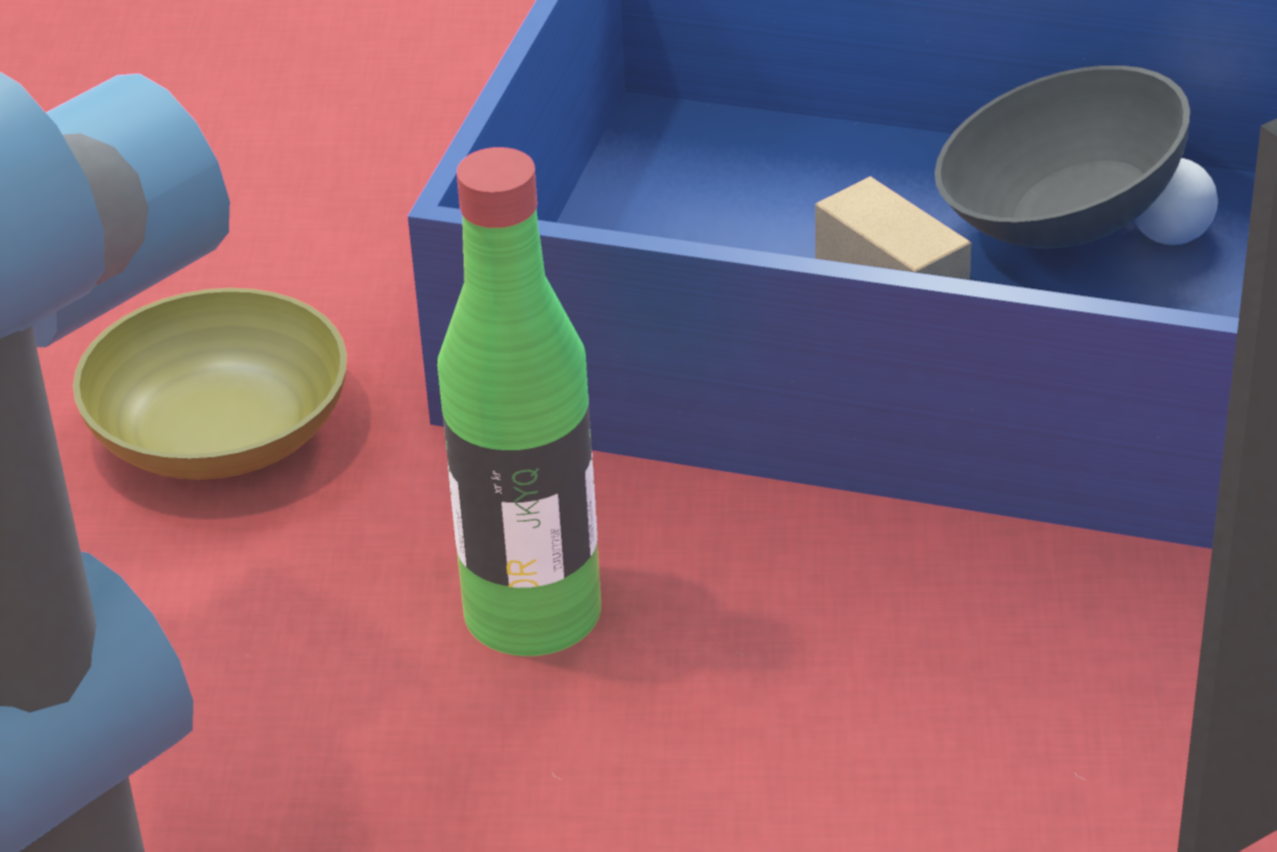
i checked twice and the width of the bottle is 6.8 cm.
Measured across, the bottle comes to 6.8 cm.
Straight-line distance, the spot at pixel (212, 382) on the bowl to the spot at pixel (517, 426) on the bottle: 32 cm.
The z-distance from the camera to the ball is 164.9 cm.
